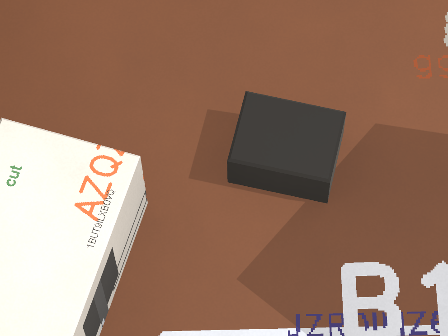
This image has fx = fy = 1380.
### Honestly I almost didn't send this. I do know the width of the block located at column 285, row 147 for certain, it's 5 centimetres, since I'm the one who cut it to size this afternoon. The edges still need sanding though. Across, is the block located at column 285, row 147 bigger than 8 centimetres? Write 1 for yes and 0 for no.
0

